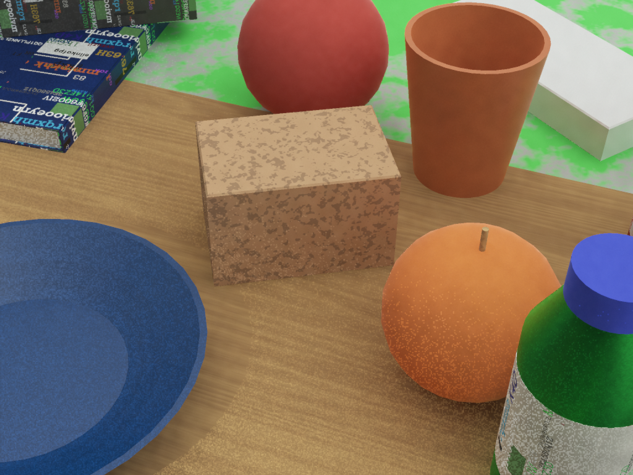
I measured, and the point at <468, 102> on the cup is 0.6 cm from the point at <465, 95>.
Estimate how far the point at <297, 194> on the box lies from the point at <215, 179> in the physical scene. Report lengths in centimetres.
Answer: 4.7
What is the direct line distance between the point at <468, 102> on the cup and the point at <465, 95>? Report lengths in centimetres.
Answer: 0.6
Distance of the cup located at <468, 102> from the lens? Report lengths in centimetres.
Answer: 56
